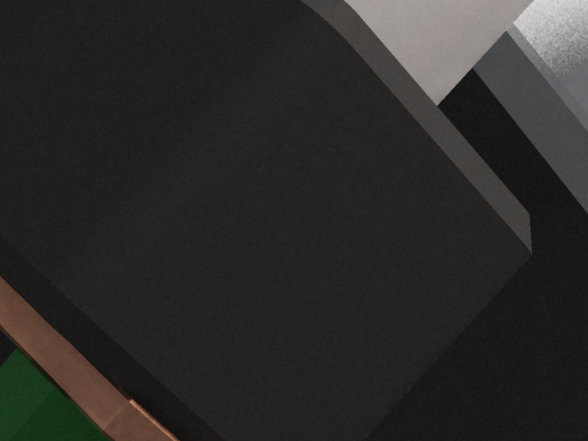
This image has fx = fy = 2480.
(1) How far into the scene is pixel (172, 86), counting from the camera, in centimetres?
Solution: 32.3 cm.
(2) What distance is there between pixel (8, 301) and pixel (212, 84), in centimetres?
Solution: 5.1 cm.
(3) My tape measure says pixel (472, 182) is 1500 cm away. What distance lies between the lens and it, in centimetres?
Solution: 1500 cm can't be right. It looks like about 33.9 cm.
